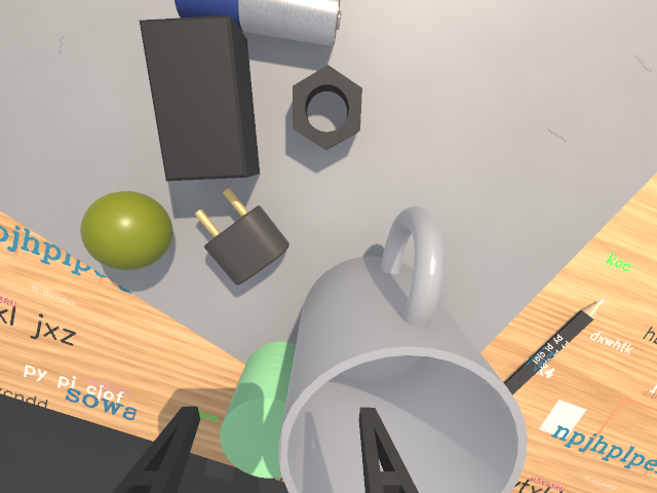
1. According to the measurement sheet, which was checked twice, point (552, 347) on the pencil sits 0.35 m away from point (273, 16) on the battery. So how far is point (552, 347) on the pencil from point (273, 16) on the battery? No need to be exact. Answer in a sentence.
It's 0.35 m.
